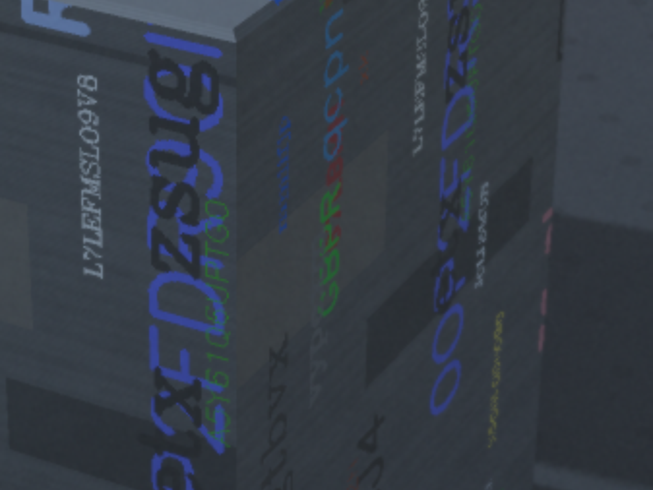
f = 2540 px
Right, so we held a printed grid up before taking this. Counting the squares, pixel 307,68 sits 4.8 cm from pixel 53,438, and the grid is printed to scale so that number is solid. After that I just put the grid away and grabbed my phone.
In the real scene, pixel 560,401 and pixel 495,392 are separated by 4.5 cm, point to point.
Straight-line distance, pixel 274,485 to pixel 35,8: 5.6 cm.
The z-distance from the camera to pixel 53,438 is 25.8 cm.
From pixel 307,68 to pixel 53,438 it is 4.8 cm.
